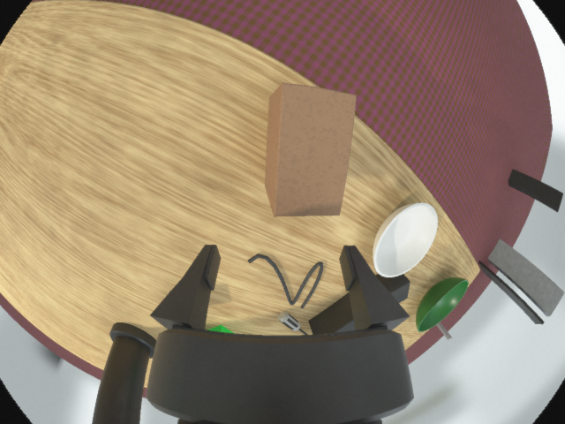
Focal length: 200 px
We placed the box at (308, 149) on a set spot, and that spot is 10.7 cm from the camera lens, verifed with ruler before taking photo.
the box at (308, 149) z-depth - 10.7 cm
